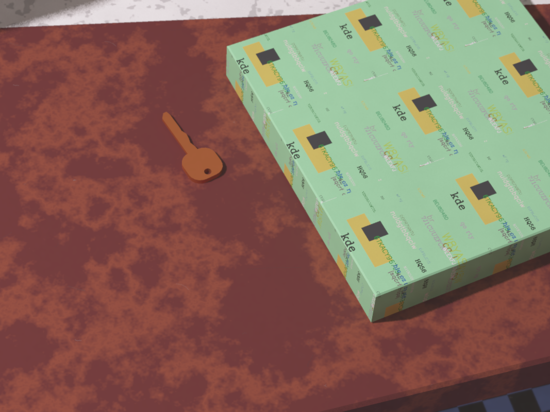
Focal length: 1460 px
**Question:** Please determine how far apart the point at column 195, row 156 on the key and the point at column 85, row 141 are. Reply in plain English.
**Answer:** About 6.1 cm.

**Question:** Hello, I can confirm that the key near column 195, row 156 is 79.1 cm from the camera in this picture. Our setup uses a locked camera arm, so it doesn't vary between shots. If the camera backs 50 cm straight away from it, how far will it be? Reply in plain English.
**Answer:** That would be 129.1 cm.

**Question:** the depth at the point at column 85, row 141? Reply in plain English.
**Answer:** 79.8 cm.

